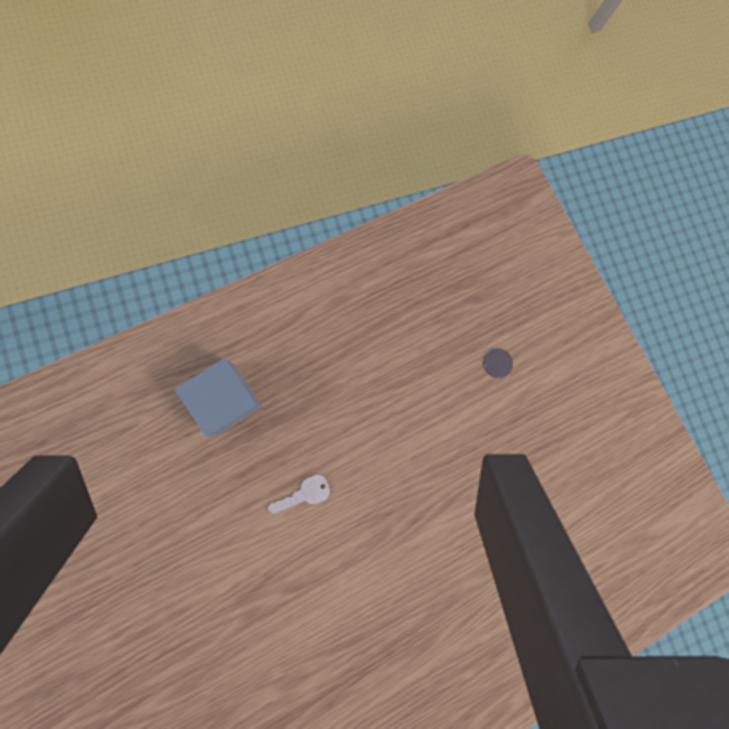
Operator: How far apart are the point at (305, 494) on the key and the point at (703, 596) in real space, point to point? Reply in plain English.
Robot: They're about 330mm apart.
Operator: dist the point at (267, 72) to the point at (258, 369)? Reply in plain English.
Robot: Roughly 1249mm in a straight line.
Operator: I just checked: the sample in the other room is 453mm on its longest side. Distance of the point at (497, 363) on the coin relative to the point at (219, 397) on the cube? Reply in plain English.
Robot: About 215mm apart.
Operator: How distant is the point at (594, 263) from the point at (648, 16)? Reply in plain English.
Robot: Roughly 1632mm in a straight line.
